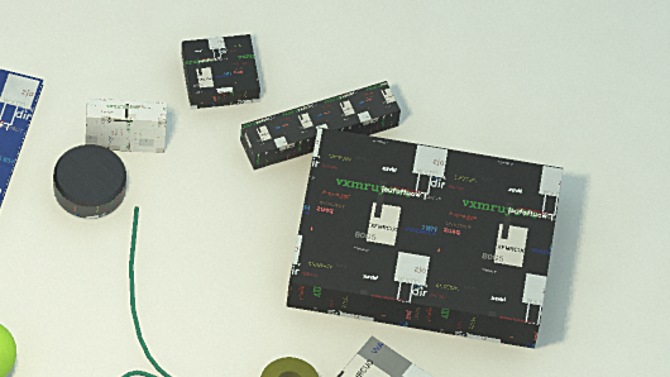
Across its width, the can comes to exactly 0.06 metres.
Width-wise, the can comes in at 0.06 metres.
